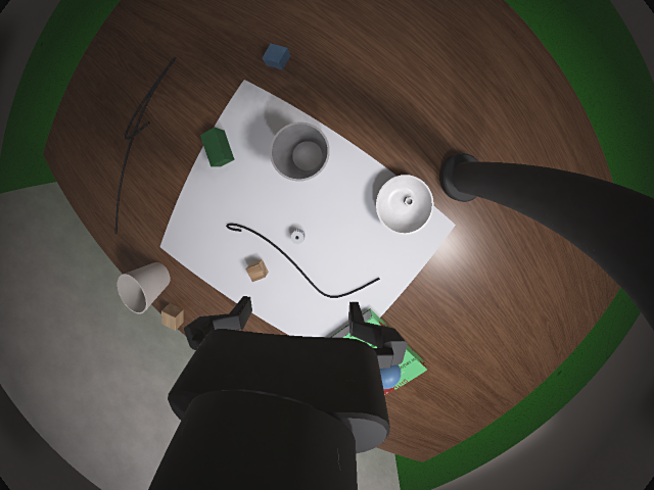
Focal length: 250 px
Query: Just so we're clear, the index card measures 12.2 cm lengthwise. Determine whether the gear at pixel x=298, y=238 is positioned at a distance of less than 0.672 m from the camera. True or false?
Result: true
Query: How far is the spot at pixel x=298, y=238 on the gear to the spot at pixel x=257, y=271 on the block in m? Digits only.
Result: 0.1
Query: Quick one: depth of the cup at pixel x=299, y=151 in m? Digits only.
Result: 0.407
